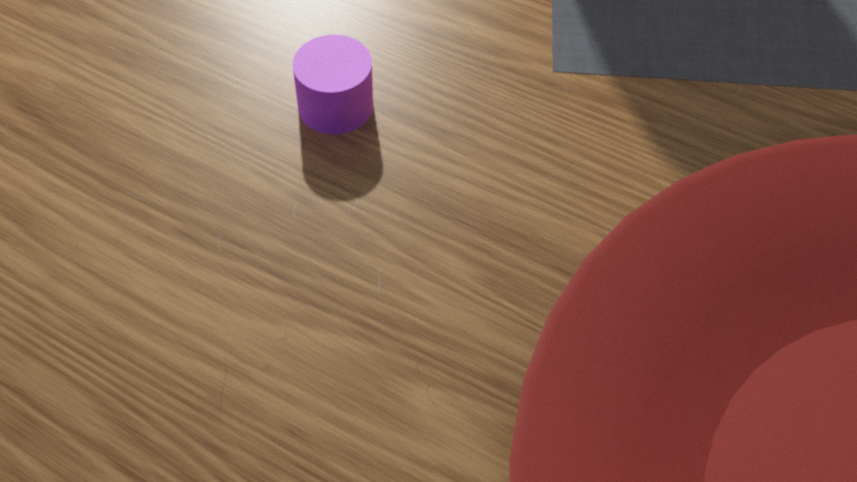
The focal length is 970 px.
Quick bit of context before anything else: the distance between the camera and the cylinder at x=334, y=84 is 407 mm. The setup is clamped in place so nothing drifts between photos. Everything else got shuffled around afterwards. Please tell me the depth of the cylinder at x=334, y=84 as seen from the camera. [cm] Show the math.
Distance from the camera ≈ 40.7 cm (from the question)
So the depth is 40.7 cm.
